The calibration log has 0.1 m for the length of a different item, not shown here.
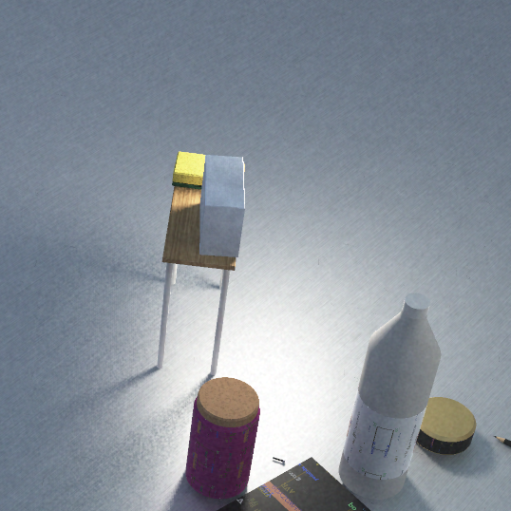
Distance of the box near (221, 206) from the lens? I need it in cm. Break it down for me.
Real size: about 14.1 cm
Opposite edges: (220, 256), (225, 155)
Size in the image = sqrt((225 - 220)^2 + (256 - 155)^2) = 101 px
Focal length: about 1300 px
Depth = focal length * real size / size in the image = 1300 * 14.1 / 101 = 181.5 cm
